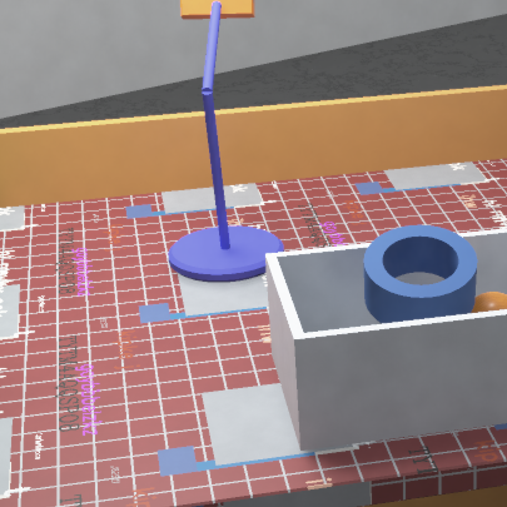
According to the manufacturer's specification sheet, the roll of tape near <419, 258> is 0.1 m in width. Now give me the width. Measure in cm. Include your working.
Physical span = 10.0 cm (your figure)
No estimate is needed, so the answer is 10.0 cm.
